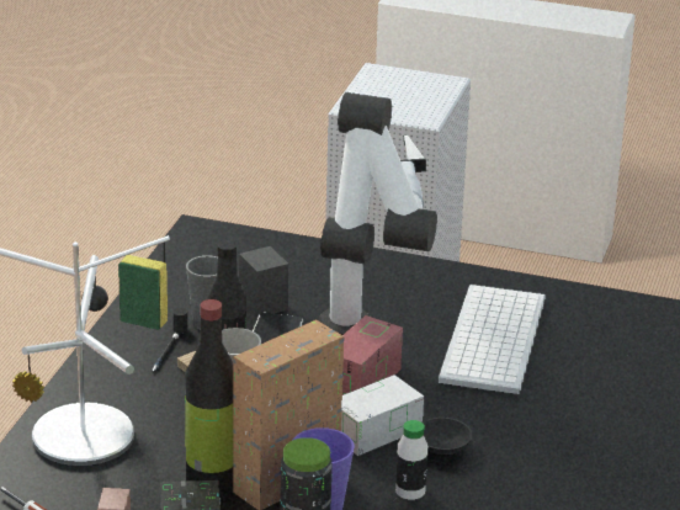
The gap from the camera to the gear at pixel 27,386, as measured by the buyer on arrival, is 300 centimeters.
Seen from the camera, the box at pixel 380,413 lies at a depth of 312 centimeters.
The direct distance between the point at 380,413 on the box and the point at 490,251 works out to 225 centimeters.
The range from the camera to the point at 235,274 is 323 centimeters.
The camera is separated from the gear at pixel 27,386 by 300 centimeters.
